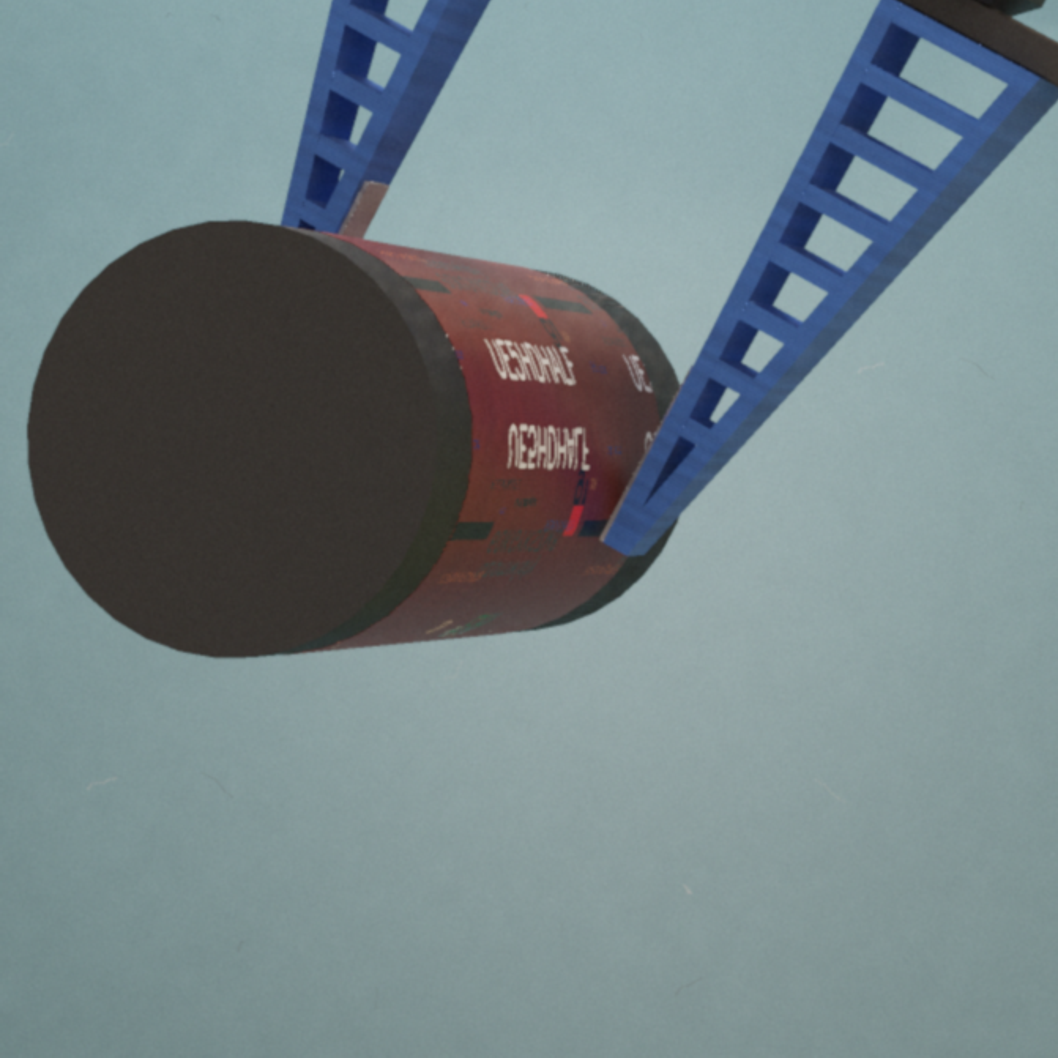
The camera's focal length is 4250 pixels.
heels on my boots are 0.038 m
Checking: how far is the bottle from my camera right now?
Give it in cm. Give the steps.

Actual span ≈ 5.7 cm
Edge pixels: (353, 238), (353, 647)
Span in the image = 647 − 238 = 409 px
Distance = focal length × actual span / span in the image = 4250 × 5.7 / 409 = 59.2 cm
